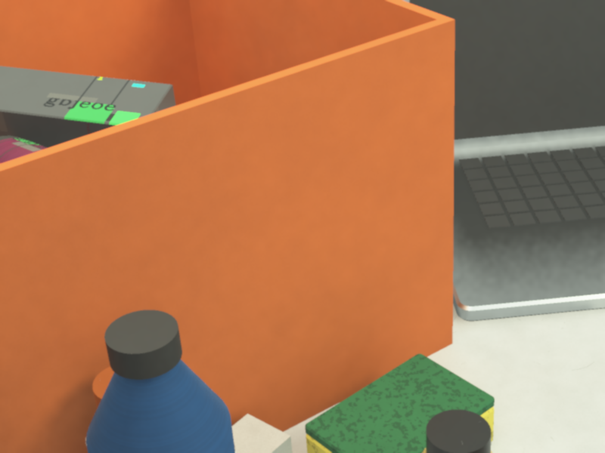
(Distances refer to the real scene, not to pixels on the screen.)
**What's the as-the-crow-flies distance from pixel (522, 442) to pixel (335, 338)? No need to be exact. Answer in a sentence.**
Measured point to point, pixel (522, 442) and pixel (335, 338) are 12 cm apart.

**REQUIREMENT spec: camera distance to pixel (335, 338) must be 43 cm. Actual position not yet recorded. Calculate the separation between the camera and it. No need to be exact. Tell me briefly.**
In camera coordinates, pixel (335, 338) has a depth of 62 cm.

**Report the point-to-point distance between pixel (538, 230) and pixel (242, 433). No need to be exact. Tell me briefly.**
The 3D distance between pixel (538, 230) and pixel (242, 433) comes to 30 cm.

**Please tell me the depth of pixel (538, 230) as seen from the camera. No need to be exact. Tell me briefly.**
Measured from the camera, pixel (538, 230) is 78 cm away.

